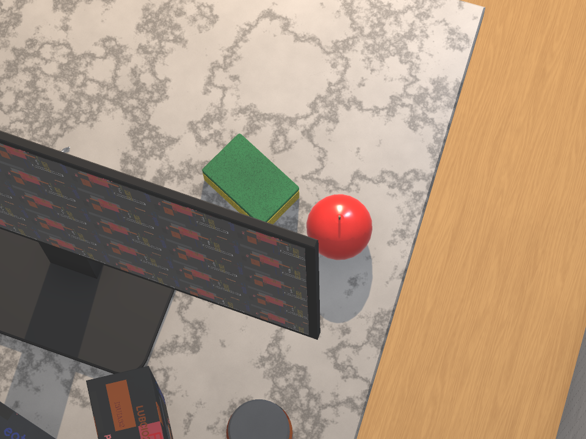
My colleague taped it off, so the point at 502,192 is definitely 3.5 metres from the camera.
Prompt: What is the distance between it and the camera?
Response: 3.5 metres

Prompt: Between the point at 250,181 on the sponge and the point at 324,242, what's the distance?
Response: 0.14 metres

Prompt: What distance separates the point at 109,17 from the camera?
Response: 2.52 metres

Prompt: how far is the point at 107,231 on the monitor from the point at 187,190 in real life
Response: 0.41 metres

